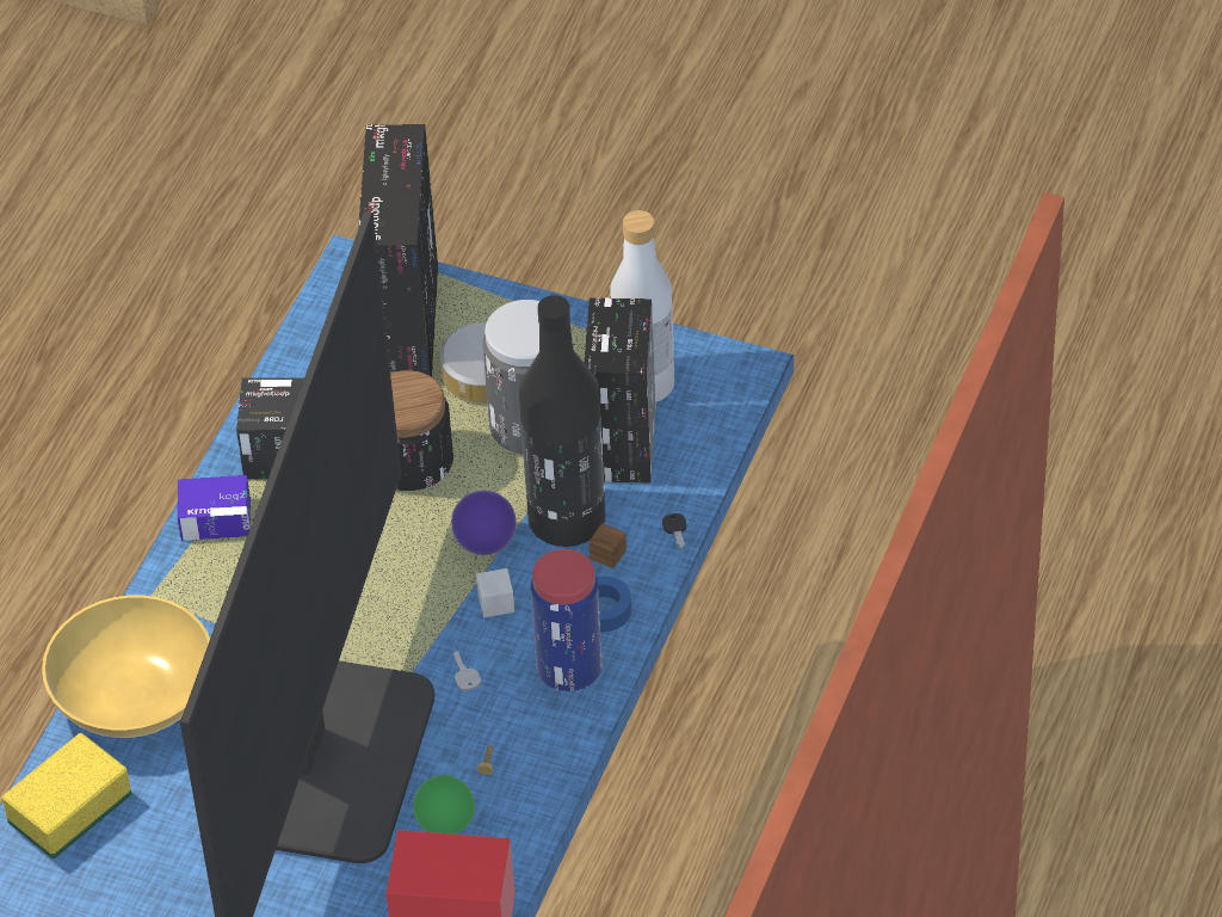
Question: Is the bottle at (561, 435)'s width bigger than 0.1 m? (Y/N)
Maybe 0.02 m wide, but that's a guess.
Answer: N.

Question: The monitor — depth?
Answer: 3.74 m.

